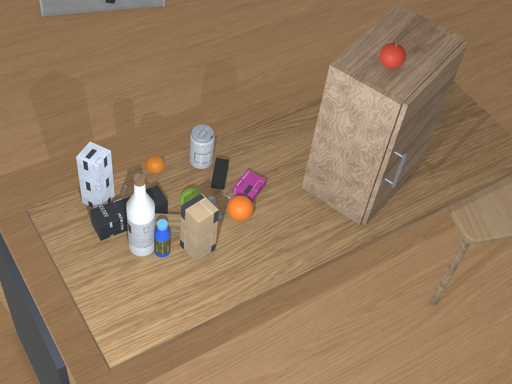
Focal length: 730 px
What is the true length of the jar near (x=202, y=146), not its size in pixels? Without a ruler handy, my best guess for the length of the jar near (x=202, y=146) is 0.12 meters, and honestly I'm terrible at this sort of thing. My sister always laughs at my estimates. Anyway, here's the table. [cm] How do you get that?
Depth ≈ 227.2 cm
Endpoints: (201, 168), (202, 124)
Apparent size = √((202 - 201)² + (168 - 124)²) = 44 px
Physical size = depth × apparent size / focal length = 227.2 × 44 / 730 = 13.7 cm
